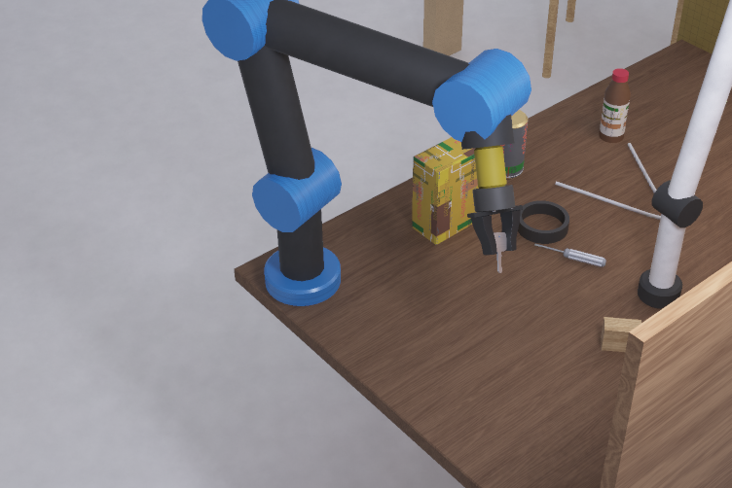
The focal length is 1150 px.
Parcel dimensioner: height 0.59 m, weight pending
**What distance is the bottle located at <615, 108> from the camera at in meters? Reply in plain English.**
Somewhere near 2.17 m.

